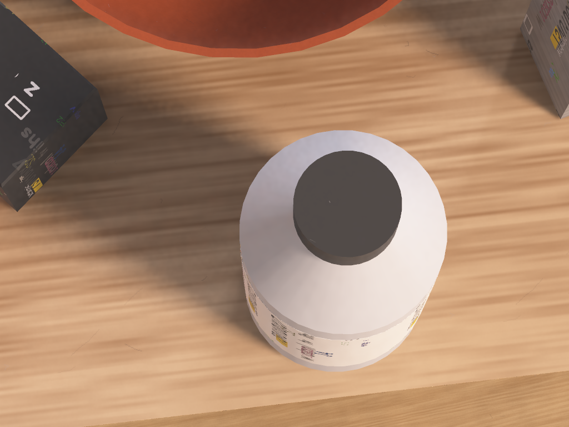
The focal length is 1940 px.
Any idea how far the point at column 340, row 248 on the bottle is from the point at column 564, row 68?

143 mm

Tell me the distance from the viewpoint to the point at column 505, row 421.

1383 mm

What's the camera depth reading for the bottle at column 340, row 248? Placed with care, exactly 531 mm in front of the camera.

531 mm

